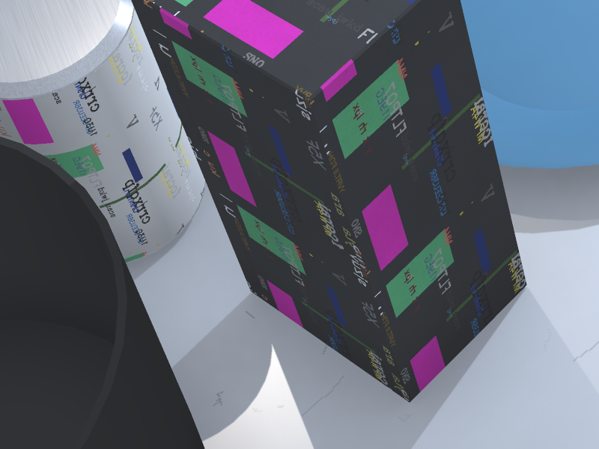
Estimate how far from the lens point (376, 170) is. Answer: 650 millimeters
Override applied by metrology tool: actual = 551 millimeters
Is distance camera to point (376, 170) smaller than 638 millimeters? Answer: yes
